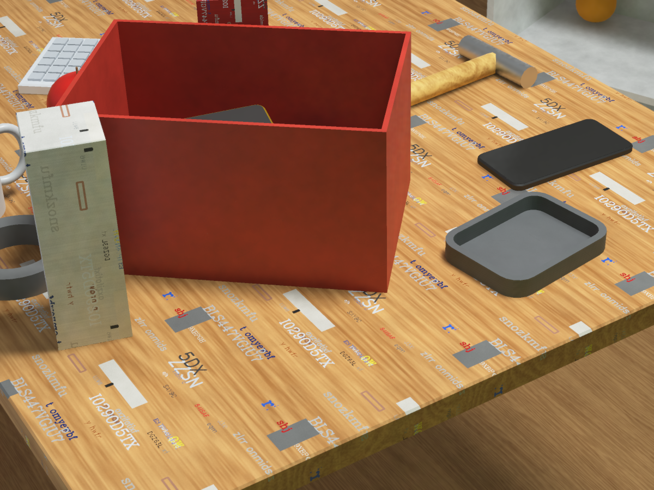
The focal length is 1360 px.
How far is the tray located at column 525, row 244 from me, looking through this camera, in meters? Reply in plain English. The tray located at column 525, row 244 has a depth from the camera of 1.305 m.
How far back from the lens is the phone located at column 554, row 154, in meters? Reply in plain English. The distance between the lens and the phone located at column 554, row 154 is 1.434 m.
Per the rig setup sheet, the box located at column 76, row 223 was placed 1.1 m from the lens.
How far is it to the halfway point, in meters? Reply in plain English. That comes to 0.55 m.
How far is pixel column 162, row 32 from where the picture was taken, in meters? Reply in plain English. Pixel column 162, row 32 has a depth from the camera of 1.323 m.
